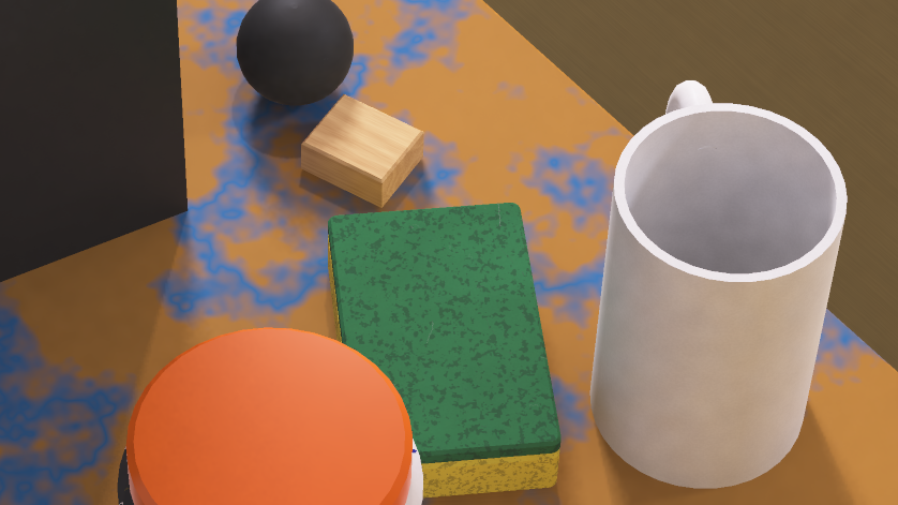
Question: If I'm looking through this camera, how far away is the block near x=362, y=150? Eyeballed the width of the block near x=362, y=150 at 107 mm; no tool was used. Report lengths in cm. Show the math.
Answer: Actual span ≈ 3.5 cm
Endpoints: (315, 127), (409, 173)
Span in pixels = √((409 − 315)² + (173 − 127)²) = 105 px
Focal length ≈ 3030 px
Depth = focal length × actual span / span in pixels = 3030 × 3.5 / 105 = 101.0 cm
